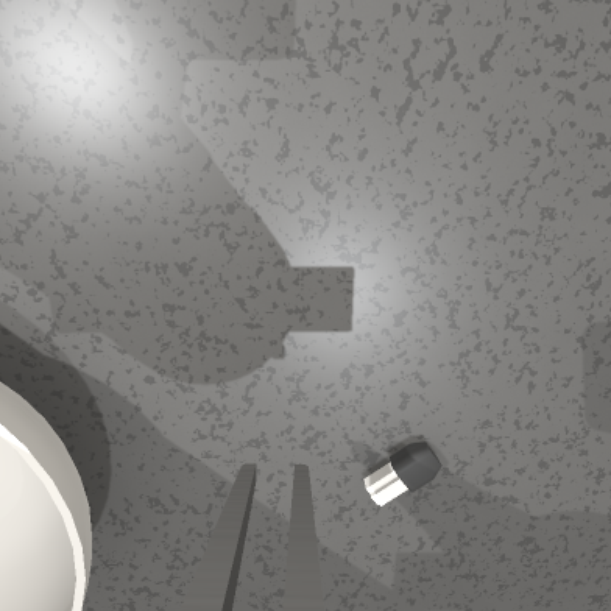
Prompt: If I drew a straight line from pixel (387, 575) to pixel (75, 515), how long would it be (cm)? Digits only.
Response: 14.8

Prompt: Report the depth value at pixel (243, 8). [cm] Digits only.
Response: 14.9

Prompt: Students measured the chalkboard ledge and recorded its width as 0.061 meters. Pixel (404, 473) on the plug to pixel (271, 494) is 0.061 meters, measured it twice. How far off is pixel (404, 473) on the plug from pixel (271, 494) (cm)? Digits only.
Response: 6.1

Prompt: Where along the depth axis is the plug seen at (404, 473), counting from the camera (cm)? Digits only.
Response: 18.3

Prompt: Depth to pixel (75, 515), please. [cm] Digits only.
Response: 14.3

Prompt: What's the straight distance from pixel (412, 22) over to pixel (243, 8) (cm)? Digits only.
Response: 5.6

